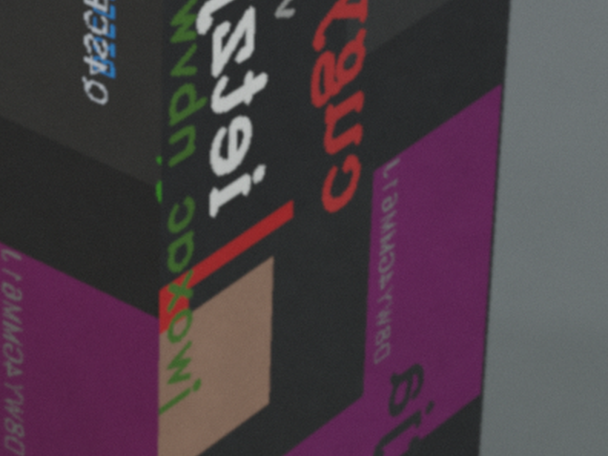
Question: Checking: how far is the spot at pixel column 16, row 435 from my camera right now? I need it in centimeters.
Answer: About 48.1 cm.

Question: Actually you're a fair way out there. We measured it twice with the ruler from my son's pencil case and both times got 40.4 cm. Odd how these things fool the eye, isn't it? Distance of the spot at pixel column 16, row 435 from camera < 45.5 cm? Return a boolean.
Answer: True

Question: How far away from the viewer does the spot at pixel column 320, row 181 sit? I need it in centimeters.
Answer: About 39.7 cm.

